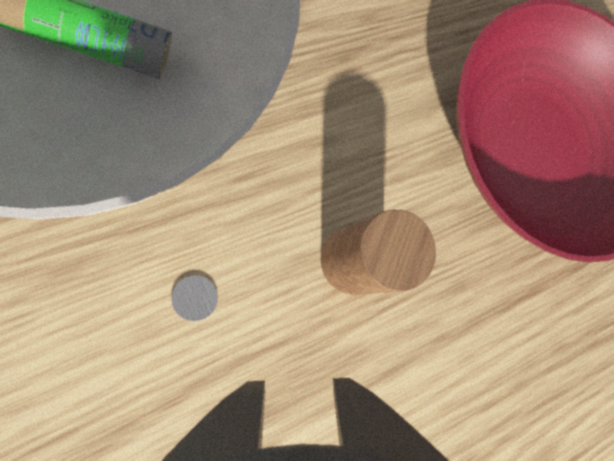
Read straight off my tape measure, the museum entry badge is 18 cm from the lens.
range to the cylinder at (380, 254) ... 20.4 cm.
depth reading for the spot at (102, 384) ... 21.5 cm.
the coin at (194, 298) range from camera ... 22.9 cm.
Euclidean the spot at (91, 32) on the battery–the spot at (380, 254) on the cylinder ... 14.7 cm.
